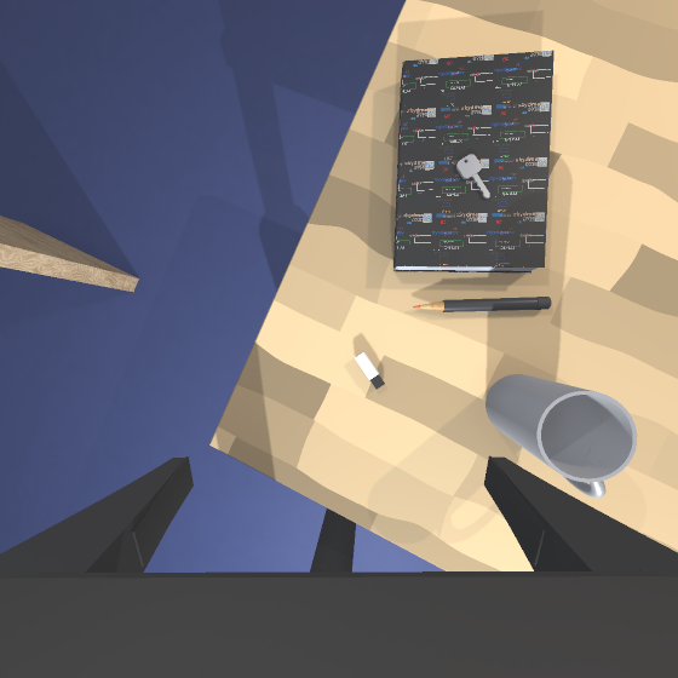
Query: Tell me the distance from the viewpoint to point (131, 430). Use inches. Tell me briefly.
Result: Along the camera's viewing axis, point (131, 430) is 45.3 inches out.
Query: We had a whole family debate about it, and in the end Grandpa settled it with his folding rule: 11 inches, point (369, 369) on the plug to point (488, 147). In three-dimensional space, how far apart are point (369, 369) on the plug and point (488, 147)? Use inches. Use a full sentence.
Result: In the real scene, point (369, 369) on the plug and point (488, 147) are separated by 11 inches, point to point.
